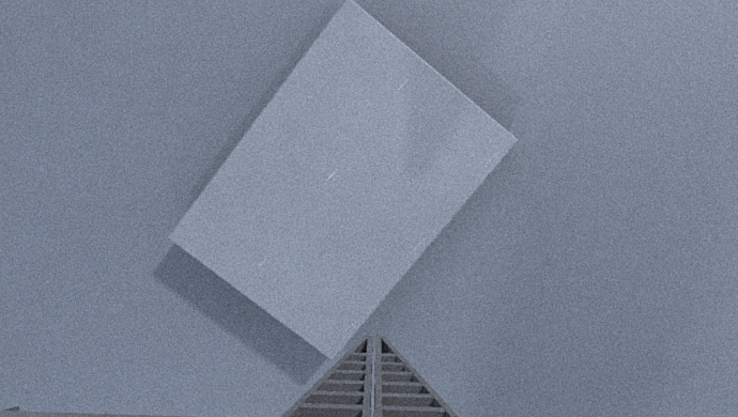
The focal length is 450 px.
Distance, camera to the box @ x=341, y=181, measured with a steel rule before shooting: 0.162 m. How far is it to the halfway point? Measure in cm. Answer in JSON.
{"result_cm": 8.1}
